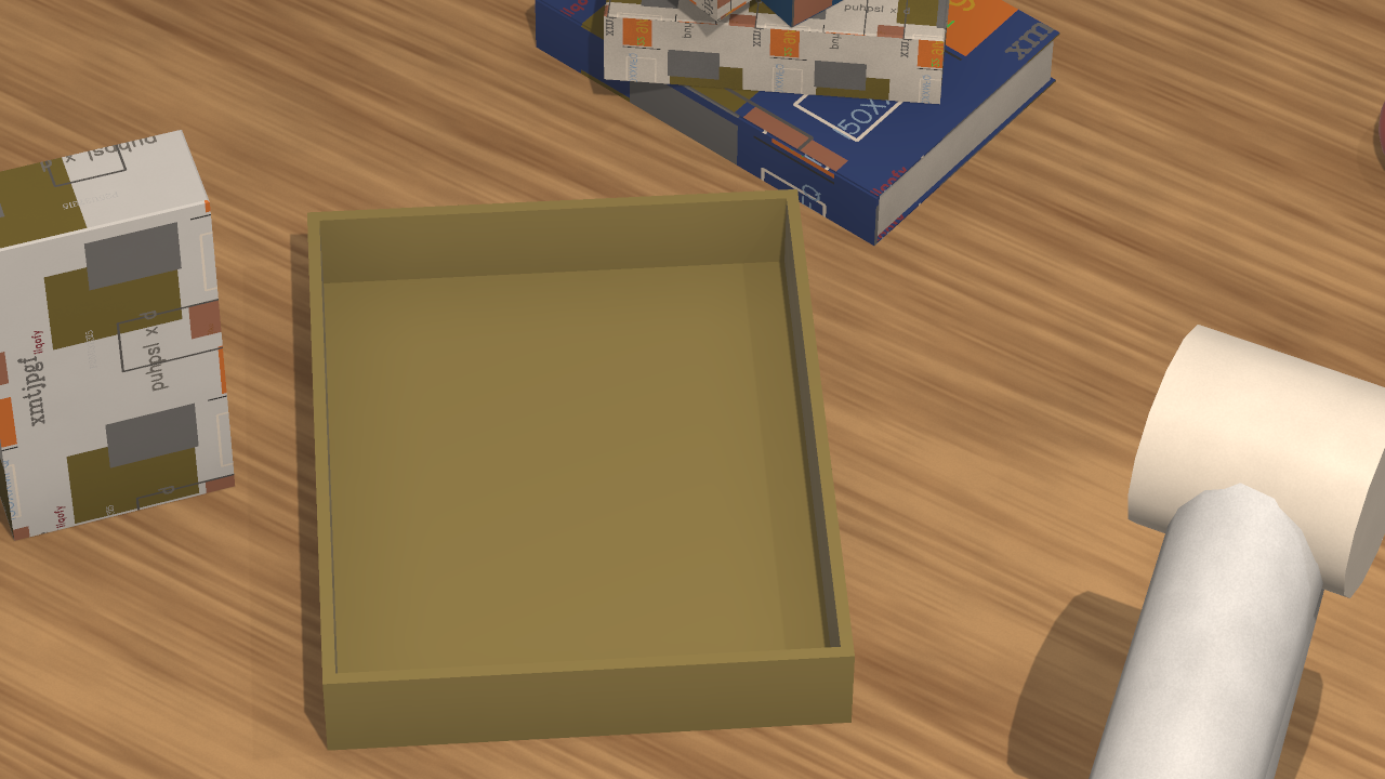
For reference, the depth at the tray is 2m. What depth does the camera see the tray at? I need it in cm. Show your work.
Depth ≈ 200.0 cm (given)
No estimate is needed, so the answer is 200.0 cm.
